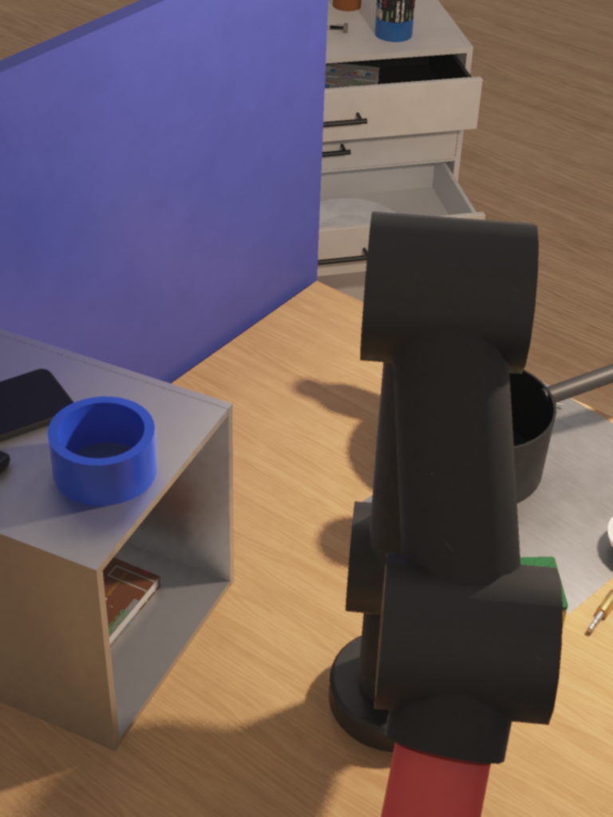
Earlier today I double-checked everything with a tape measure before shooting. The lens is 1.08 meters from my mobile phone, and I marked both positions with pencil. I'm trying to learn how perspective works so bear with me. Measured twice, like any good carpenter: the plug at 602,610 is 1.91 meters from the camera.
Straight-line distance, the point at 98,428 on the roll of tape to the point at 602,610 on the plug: 0.78 meters.
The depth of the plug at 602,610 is 1.91 meters.
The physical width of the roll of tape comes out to 0.12 meters.
